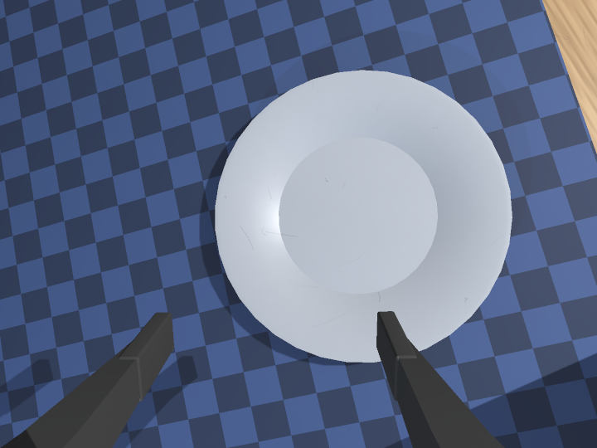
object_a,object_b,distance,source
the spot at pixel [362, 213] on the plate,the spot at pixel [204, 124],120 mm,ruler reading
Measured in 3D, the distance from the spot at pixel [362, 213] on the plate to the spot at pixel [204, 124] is 120 mm.
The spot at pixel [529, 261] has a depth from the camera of 243 mm.
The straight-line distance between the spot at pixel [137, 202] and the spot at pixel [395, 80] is 181 mm.
